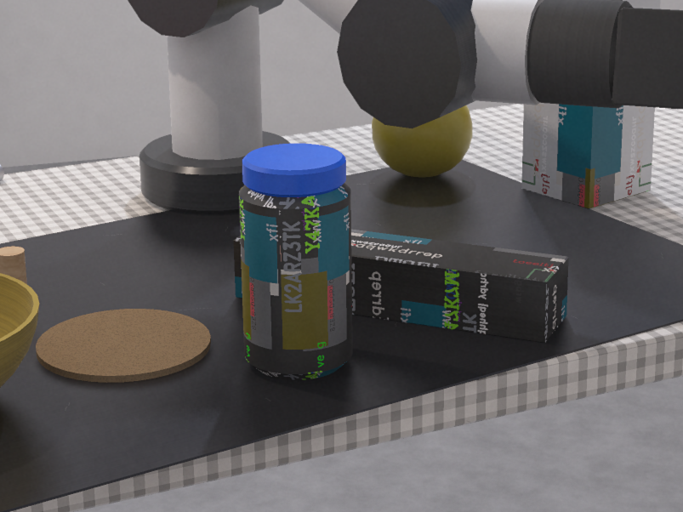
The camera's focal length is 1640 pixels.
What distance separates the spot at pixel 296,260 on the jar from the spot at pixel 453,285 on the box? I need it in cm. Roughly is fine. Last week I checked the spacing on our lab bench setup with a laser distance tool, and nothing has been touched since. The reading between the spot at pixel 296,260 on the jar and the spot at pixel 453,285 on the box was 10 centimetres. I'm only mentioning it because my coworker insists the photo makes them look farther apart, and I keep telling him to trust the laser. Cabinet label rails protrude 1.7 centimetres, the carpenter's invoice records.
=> 10
